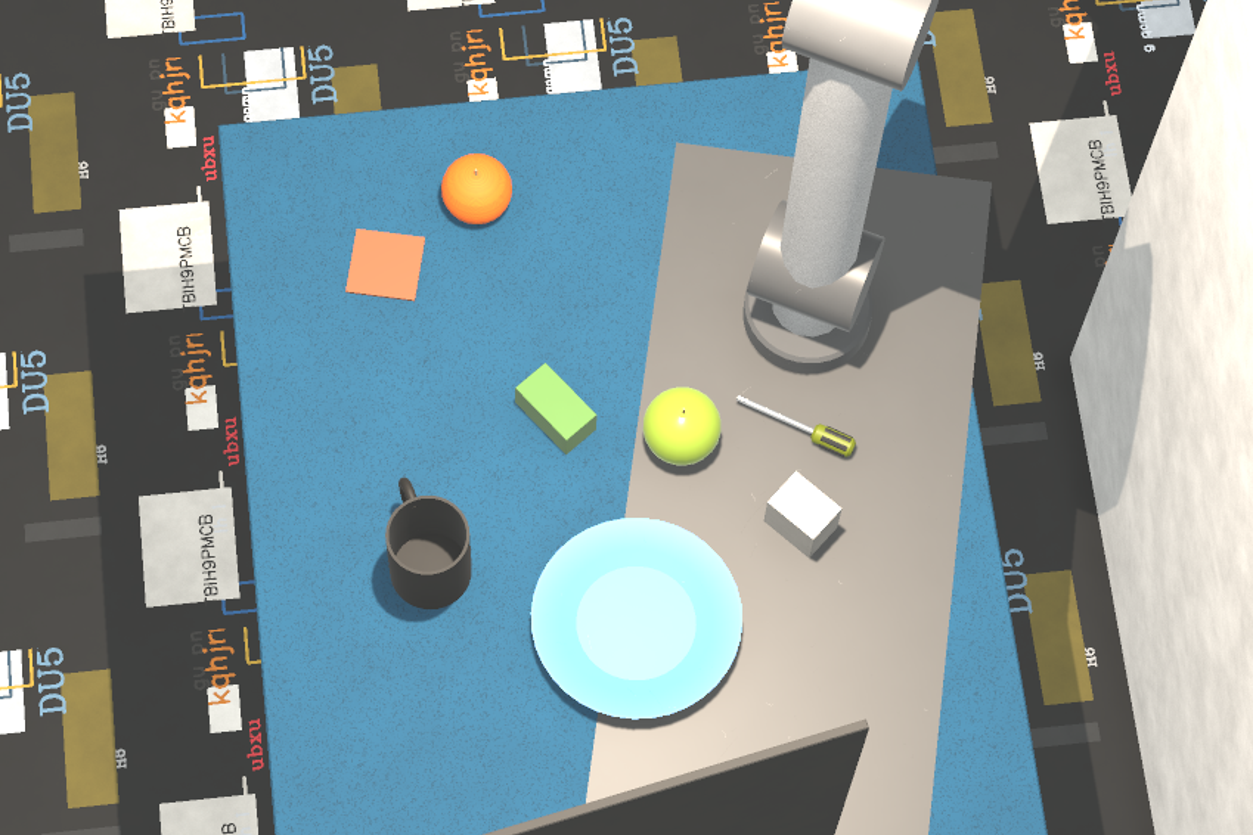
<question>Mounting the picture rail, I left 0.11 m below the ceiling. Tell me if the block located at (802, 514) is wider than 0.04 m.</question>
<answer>yep</answer>
